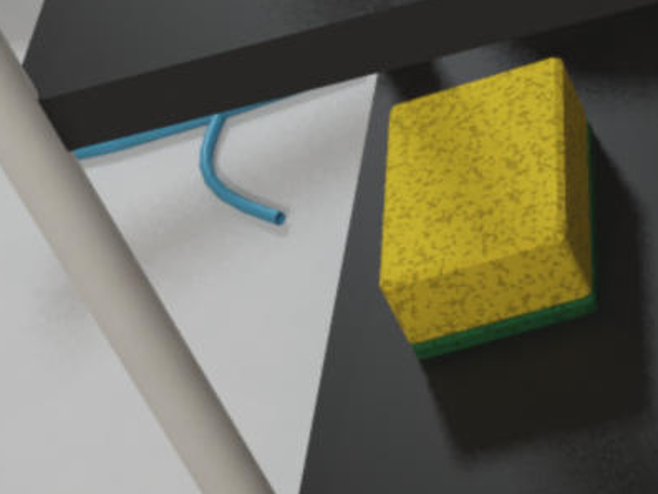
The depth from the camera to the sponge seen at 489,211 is 0.849 metres.
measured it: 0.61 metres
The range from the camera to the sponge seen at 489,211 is 0.61 metres.
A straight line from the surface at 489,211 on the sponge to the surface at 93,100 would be 0.13 metres long.
